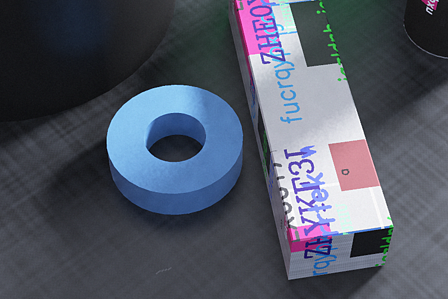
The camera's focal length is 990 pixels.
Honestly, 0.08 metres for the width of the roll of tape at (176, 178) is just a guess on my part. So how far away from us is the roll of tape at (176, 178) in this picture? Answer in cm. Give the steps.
Physical size ≈ 6.9 cm
Endpoints: (107, 149), (242, 149)
Size in pixels = 242 − 107 = 135 px
Depth = focal length × physical size ÷ size in pixels = 990 × 6.9 ÷ 135 = 50.6 cm
